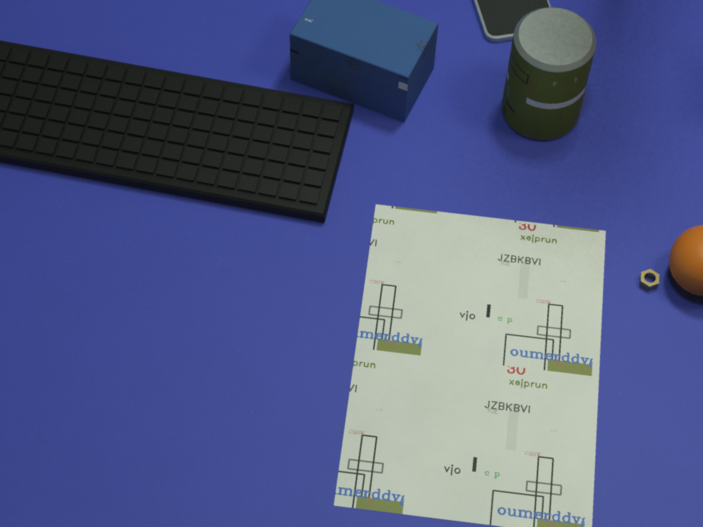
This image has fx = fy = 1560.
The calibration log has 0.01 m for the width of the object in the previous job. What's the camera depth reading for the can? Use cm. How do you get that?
True size ≈ 7.2 cm
Edge pixels: (508, 64), (586, 82)
Size in the image = √((586 − 508)² + (82 − 64)²) = 80 px
Distance = focal length × true size ÷ size in the image = 1560 × 7.2 ÷ 80 = 140.4 cm
